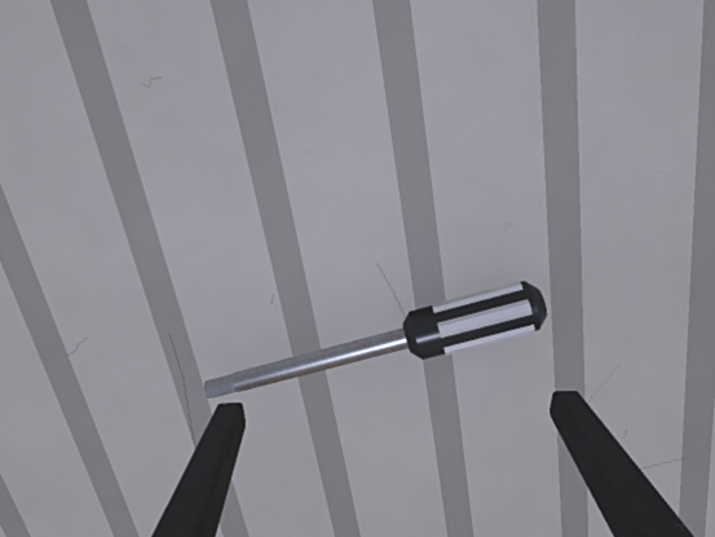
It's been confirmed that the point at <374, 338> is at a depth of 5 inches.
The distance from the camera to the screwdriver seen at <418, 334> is 5 inches.
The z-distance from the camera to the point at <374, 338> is 5 inches.
